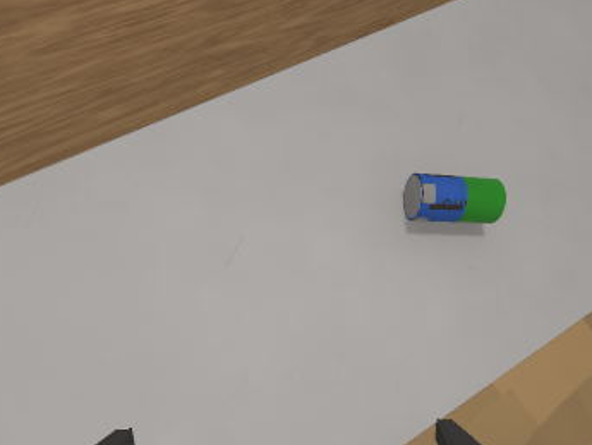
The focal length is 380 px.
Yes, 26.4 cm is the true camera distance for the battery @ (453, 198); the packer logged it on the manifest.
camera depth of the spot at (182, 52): 71.2 cm
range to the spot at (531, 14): 40.7 cm
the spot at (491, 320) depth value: 26.6 cm
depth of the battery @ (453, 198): 26.4 cm
